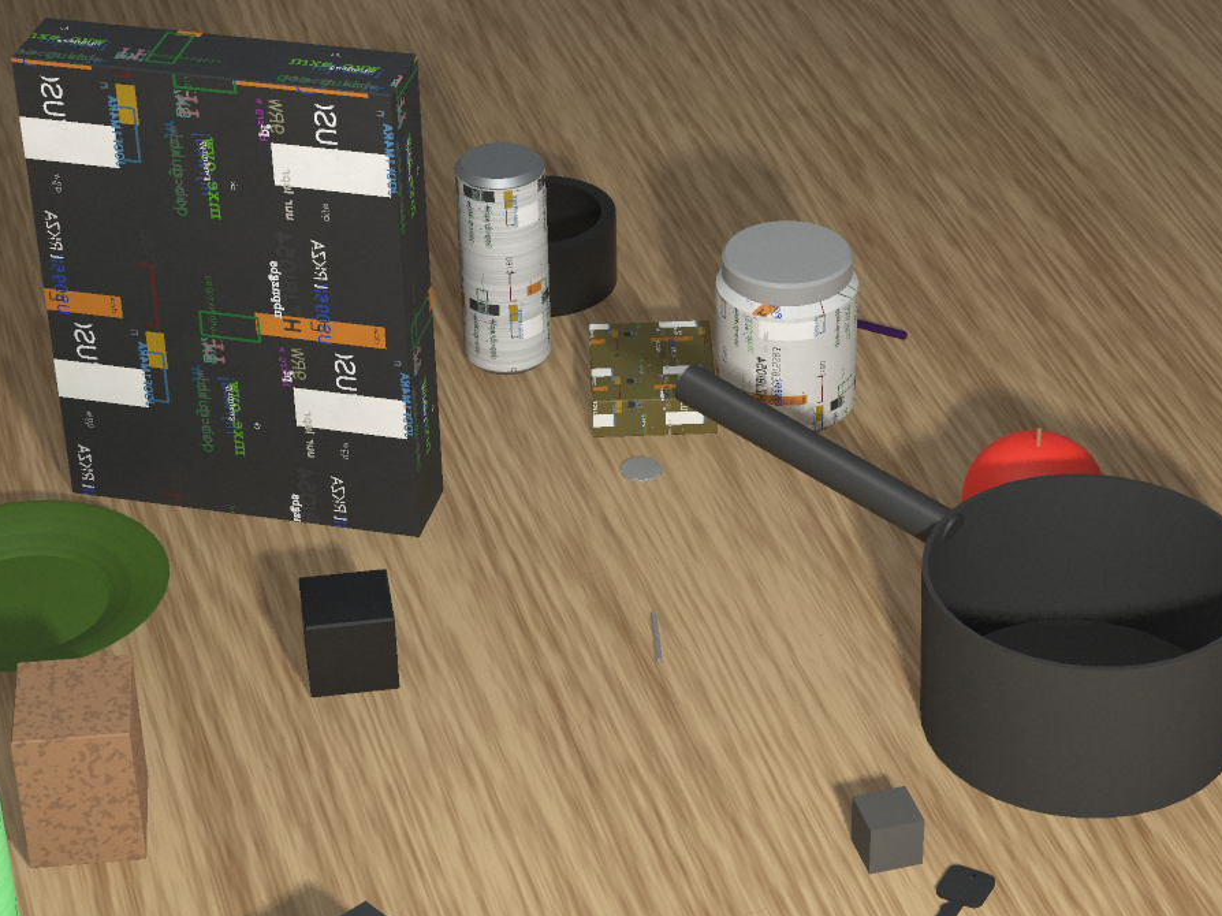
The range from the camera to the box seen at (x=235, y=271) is 1.77 m.
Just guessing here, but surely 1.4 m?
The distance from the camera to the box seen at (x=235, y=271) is 1.77 m.
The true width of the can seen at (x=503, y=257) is 0.05 m.
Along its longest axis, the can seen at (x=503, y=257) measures 0.14 m.
